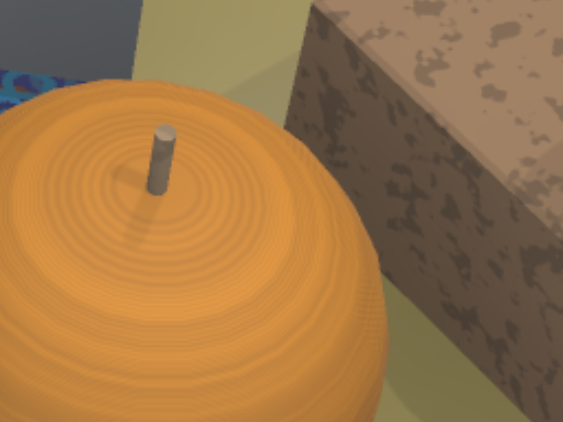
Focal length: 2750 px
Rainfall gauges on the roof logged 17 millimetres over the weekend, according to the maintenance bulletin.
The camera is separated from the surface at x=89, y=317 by 316 millimetres.
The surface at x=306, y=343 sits 324 millimetres from the camera.
